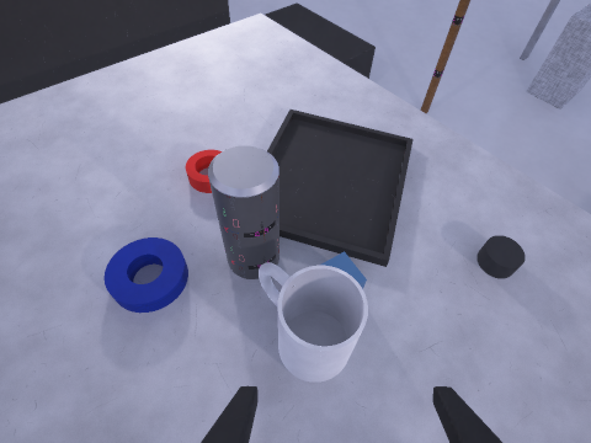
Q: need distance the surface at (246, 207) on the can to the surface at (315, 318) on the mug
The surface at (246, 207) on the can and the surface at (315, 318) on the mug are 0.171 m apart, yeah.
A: 0.171 m
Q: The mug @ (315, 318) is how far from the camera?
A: 0.443 m
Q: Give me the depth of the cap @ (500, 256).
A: 0.473 m
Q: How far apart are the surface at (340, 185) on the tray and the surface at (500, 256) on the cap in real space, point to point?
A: 0.244 m
